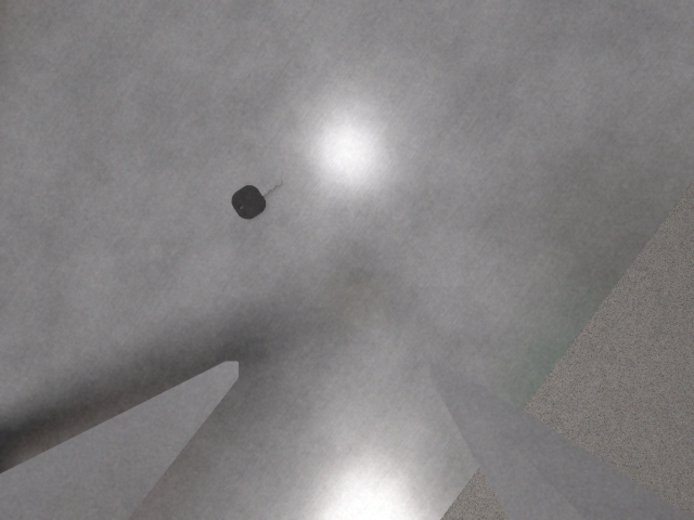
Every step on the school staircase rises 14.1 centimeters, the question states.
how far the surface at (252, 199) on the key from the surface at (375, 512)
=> Around 27.8 centimeters
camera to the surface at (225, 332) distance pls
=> Around 22 centimeters
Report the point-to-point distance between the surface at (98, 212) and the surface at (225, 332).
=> Around 15.3 centimeters
